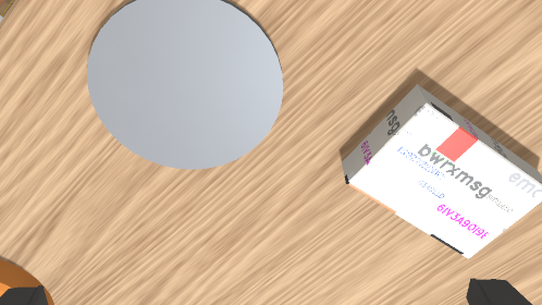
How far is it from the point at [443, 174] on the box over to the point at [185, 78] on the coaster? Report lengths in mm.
approximately 141 millimeters
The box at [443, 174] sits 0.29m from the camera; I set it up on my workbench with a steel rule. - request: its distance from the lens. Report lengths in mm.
290 millimeters
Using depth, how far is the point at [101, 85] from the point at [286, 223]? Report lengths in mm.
approximately 133 millimeters
